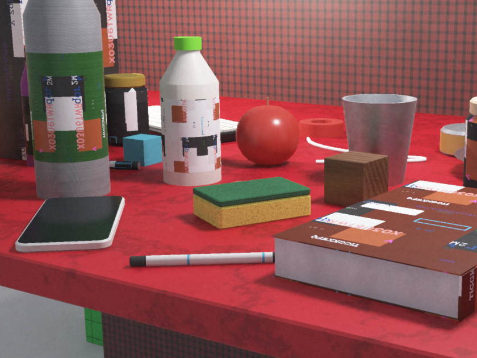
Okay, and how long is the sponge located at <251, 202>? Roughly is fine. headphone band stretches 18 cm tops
11 cm
